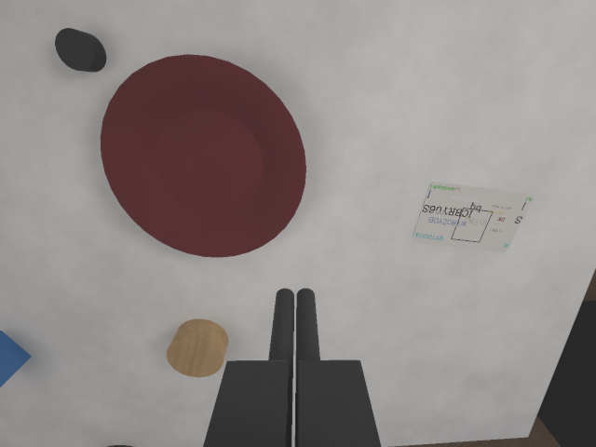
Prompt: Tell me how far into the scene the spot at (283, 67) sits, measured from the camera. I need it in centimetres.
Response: The depth is 18.7 cm.

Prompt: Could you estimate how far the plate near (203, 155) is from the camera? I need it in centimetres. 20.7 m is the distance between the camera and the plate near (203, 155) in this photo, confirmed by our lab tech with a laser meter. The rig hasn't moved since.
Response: I think there's been a mix-up: it looks like 20.7 cm, not 20.7 m.

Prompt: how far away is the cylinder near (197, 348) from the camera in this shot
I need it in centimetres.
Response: That's 26 cm.

